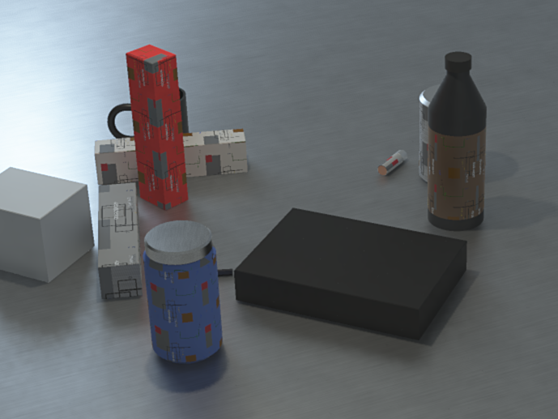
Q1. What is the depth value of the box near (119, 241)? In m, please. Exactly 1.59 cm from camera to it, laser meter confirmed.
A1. Roughly 1.59 m. The 1.59 cm figure must have the wrong number or unit.

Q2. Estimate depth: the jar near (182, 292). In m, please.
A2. 1.4 m

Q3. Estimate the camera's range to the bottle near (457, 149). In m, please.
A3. 1.6 m

